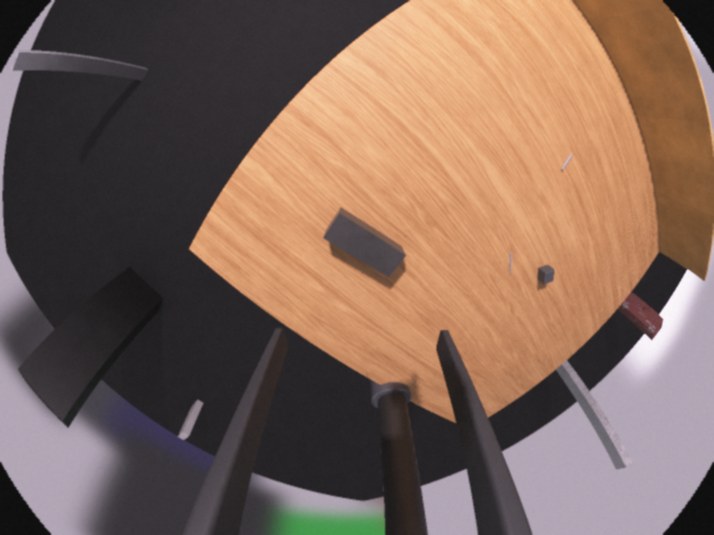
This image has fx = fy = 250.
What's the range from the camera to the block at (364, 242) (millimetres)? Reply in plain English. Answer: Its depth is about 325 mm.
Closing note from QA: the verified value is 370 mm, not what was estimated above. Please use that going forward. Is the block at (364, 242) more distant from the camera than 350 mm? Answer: yes
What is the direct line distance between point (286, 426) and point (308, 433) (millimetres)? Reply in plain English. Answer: 287 mm
